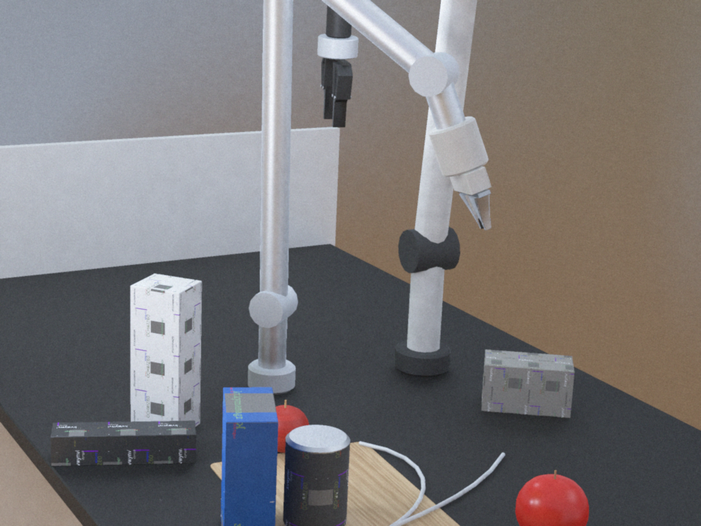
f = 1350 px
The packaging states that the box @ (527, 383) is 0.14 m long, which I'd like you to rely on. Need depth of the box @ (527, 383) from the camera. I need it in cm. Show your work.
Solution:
Physical span ≈ 14.0 cm (from the question)
Edges: (483, 380), (572, 387)
Span in pixels = √((572 − 483)² + (387 − 380)²) = 89 px
Distance = focal length × physical span ÷ span in pixels = 1350 × 14.0 ÷ 89 = 212.4 cm
